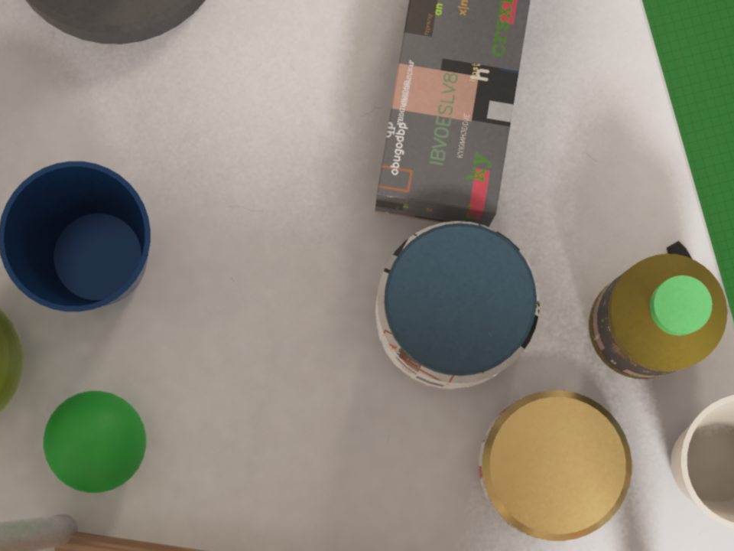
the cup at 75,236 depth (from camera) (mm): 1077
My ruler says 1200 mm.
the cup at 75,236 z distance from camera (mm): 1200
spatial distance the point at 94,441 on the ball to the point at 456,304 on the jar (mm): 239
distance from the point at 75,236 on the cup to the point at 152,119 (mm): 93
